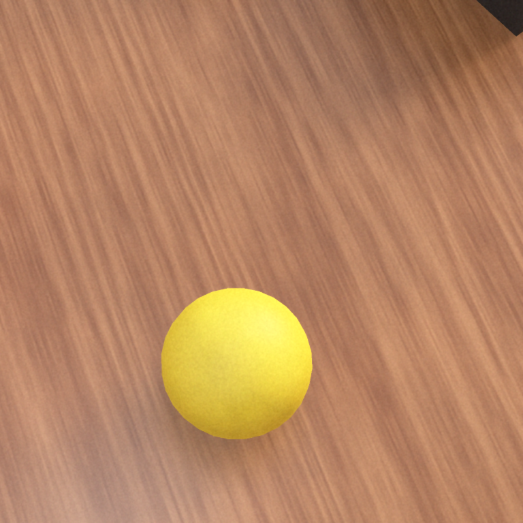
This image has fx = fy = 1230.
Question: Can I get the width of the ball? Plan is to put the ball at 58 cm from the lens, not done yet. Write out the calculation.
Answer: Depth: about 31.6 cm
Endpoints: (161, 363), (311, 363)
Apparent span = 311 - 161 = 150 px
Real span = depth * apparent span / focal length = 31.6 * 150 / 1230 = 3.9 cm
